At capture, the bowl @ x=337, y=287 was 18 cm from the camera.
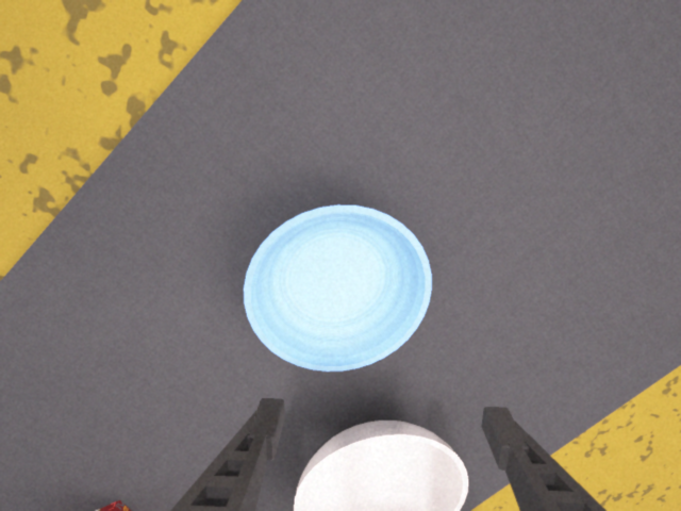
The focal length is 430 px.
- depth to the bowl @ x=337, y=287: 18 cm
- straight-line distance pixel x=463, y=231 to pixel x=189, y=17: 13 cm
